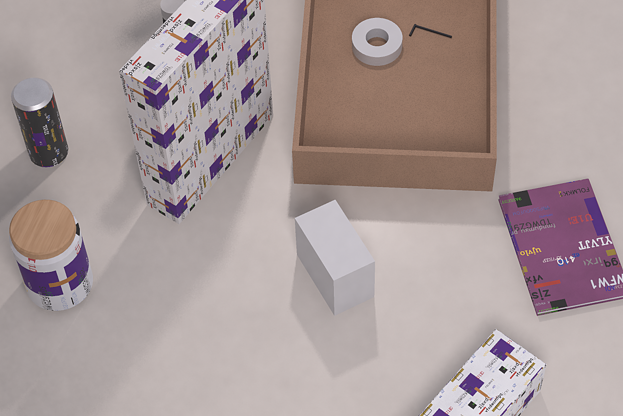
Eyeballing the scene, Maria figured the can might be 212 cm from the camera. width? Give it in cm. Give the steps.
Depth ≈ 196.7 cm
Edge pixels: (20, 128), (59, 116)
Apparent size = √((59 - 20)² + (128 - 116)²) = 41 px
Focal length ≈ 1530 px
Real size = depth × apparent size / focal length = 196.7 × 41 / 1530 = 5.3 cm
